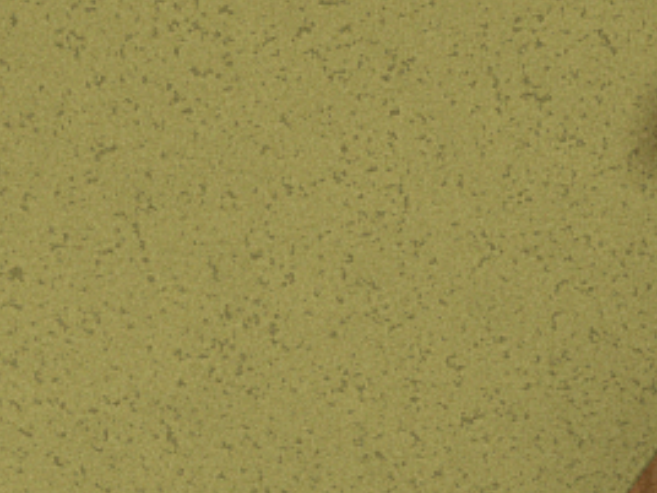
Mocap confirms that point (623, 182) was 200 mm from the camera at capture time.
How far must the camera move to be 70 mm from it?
130 mm
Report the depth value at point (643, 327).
206 mm
